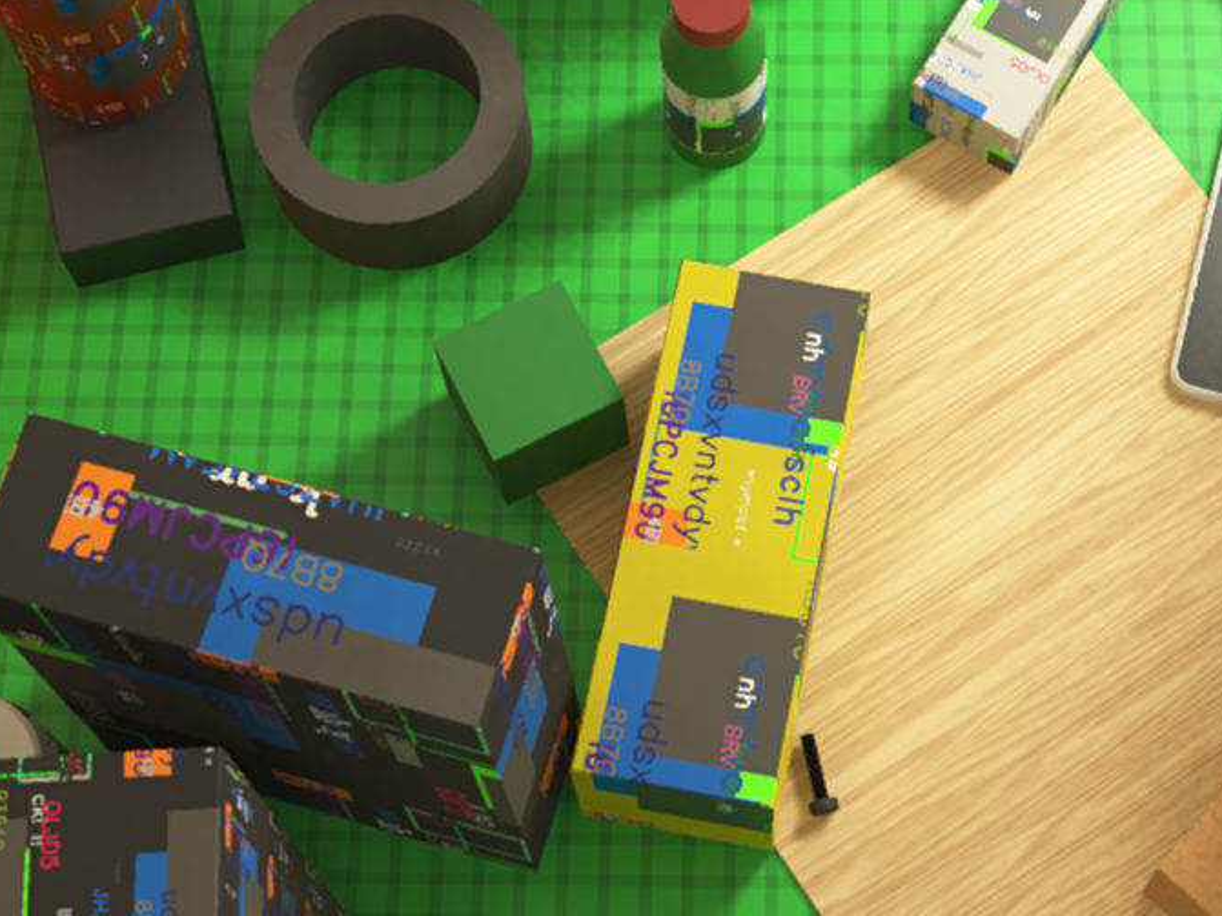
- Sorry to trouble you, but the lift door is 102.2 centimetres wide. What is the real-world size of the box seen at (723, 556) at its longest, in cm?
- 21 centimetres.
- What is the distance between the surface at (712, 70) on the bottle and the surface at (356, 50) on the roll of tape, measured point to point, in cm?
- 16.6 centimetres.
